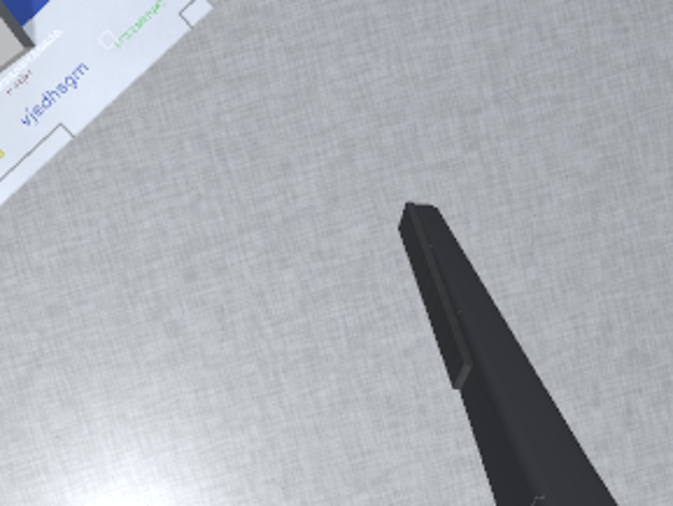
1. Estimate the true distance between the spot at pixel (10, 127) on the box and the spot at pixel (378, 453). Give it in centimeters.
24.5 centimetres
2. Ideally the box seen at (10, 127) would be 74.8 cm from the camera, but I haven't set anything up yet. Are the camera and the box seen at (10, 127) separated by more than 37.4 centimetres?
No
